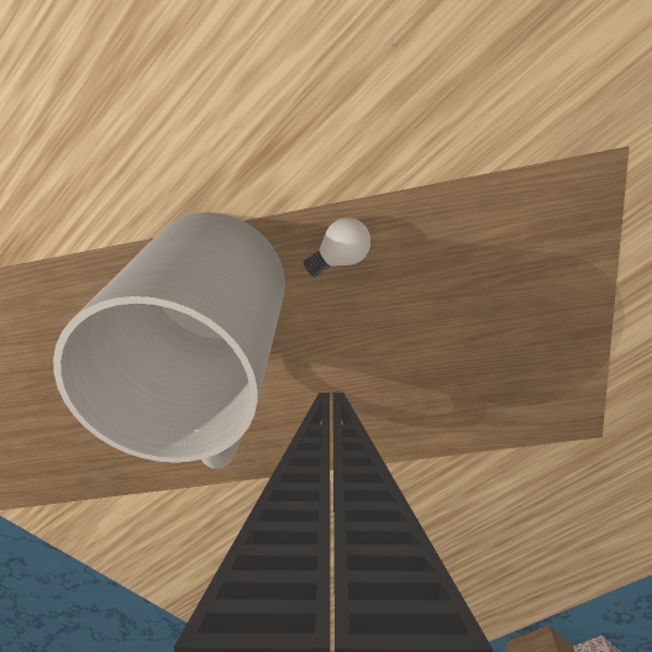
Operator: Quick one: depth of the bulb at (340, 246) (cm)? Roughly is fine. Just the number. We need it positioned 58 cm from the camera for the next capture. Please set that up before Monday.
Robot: 26
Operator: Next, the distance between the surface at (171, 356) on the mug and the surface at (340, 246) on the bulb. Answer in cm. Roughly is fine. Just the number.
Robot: 12
